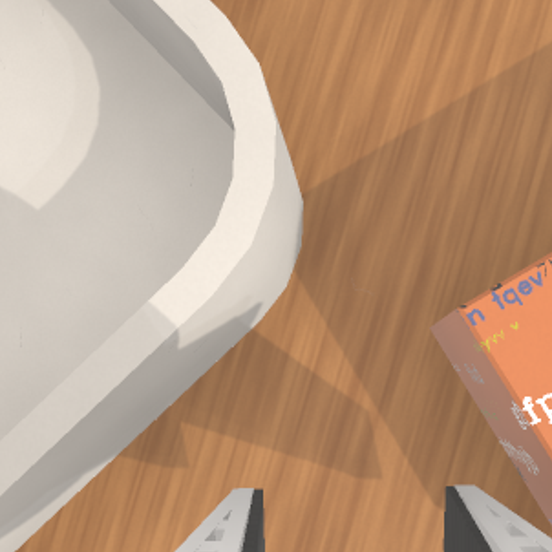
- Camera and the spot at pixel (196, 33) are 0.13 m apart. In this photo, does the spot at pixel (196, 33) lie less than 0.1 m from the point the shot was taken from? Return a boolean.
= false
